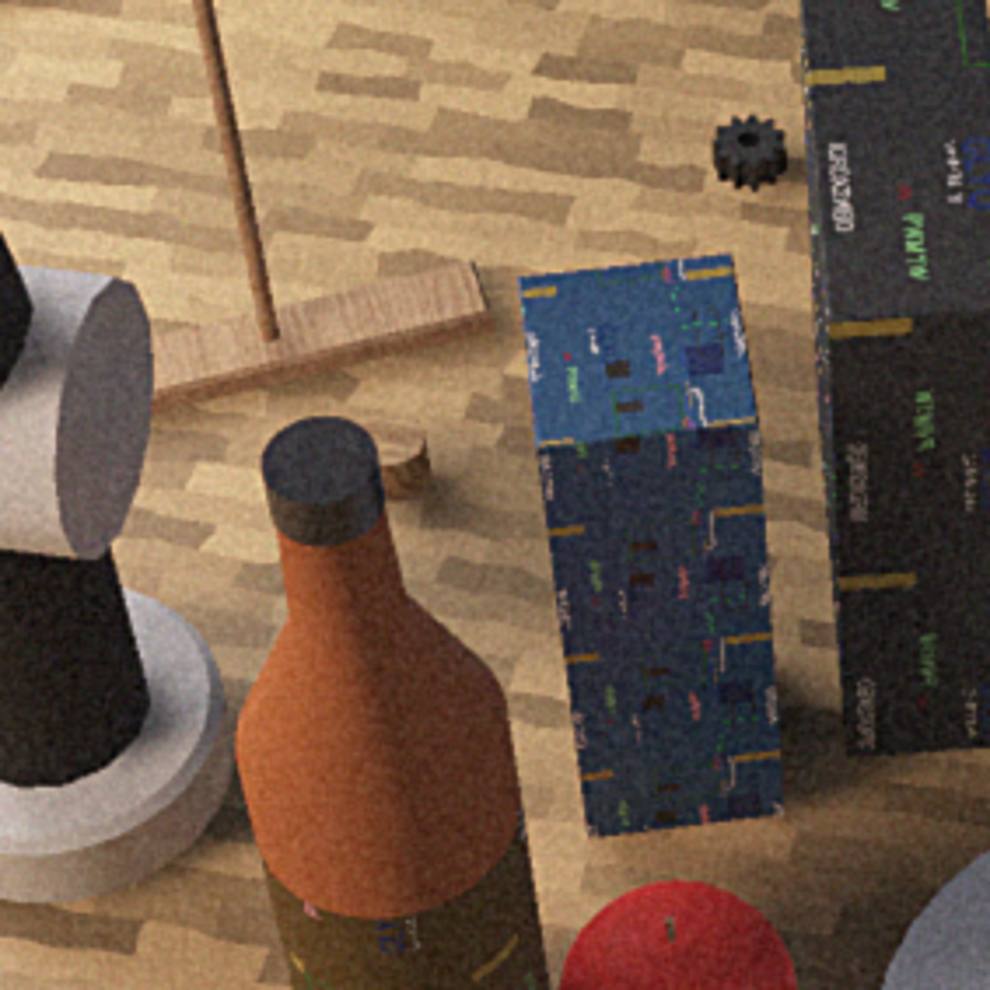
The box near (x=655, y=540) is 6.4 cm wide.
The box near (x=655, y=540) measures 6.4 cm across.
